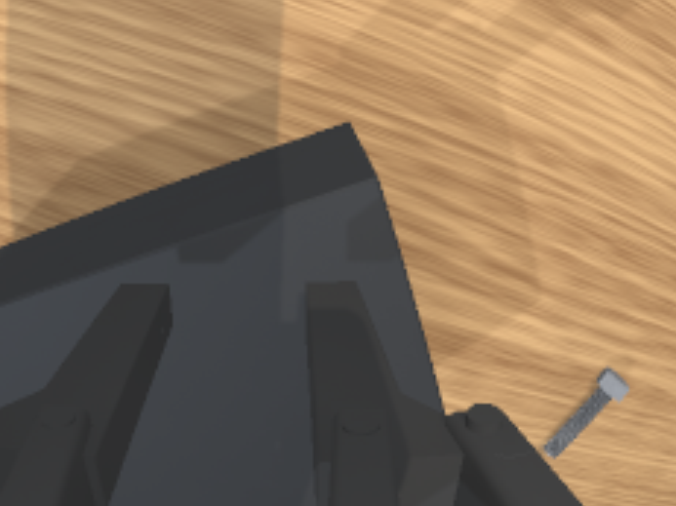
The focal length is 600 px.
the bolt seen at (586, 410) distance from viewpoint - 22.4 centimetres
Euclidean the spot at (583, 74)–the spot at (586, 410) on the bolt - 13 centimetres
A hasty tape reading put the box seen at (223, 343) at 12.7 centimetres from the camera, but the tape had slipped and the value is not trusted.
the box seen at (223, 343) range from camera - 13.4 centimetres
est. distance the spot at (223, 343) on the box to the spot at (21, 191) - 10.1 centimetres
